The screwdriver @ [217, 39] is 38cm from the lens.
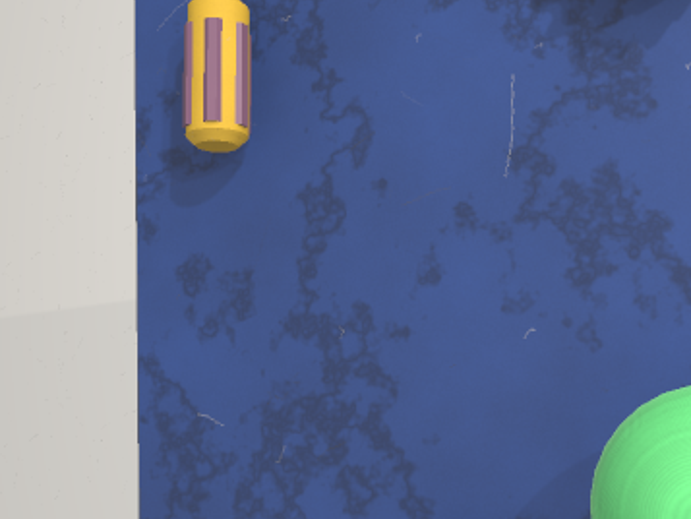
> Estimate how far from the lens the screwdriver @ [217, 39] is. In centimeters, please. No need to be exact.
That's 38cm.
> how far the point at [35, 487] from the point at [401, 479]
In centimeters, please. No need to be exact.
I get 121cm.
